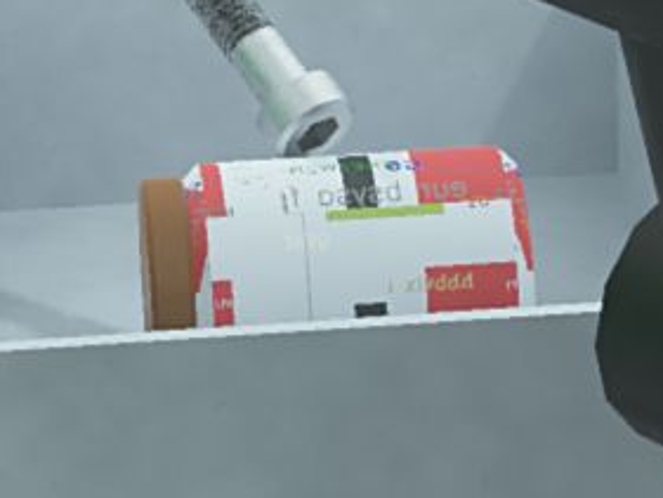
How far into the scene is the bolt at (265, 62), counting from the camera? 5 feet.
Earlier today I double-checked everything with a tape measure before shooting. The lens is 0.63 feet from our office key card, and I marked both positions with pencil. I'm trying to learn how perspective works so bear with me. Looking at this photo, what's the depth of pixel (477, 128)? 6 feet.
